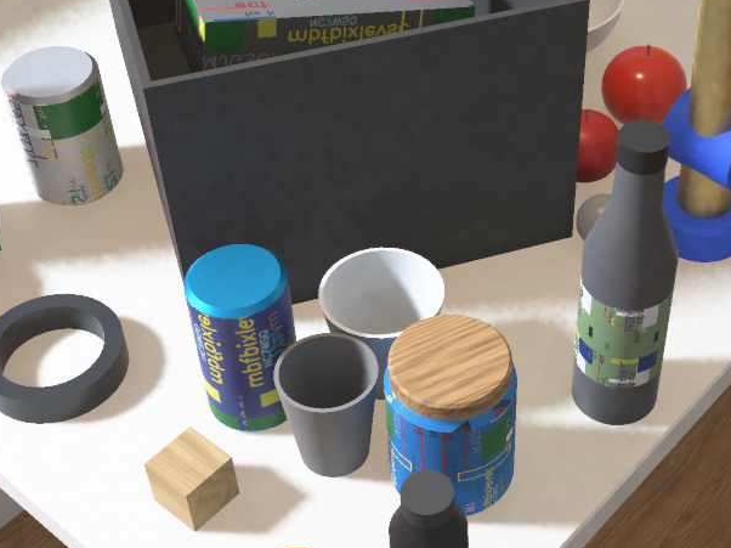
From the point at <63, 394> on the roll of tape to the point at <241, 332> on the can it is 16 cm.
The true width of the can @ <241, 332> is 6 cm.
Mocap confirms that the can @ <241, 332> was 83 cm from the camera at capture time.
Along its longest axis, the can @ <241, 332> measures 13 cm.
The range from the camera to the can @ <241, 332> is 83 cm.
